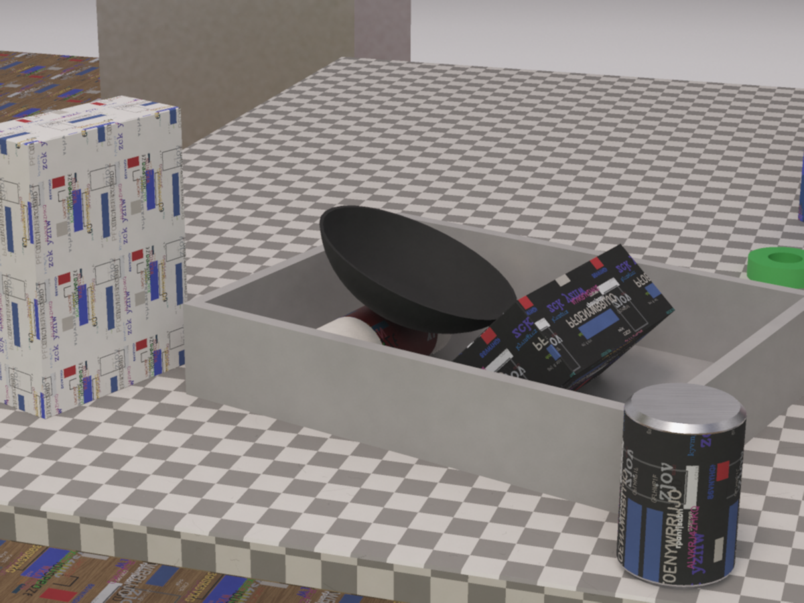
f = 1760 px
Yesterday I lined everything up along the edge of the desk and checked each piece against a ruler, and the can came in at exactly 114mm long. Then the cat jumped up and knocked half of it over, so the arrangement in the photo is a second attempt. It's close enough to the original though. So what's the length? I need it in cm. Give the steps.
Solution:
Real size ≈ 11.4 cm (given)
No estimate is needed, so the answer is 11.4 cm.
